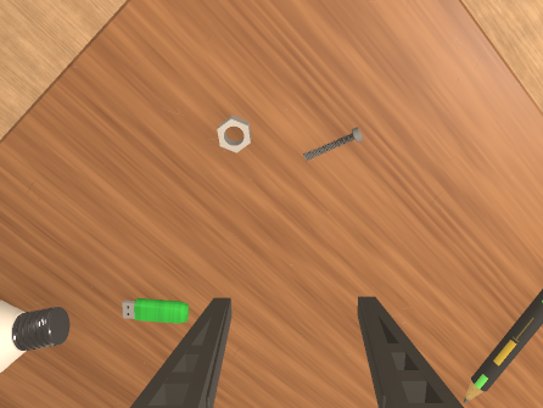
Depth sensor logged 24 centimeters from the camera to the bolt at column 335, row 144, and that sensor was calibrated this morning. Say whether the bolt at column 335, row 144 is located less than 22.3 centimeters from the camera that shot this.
no

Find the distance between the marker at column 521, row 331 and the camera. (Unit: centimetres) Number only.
28.7

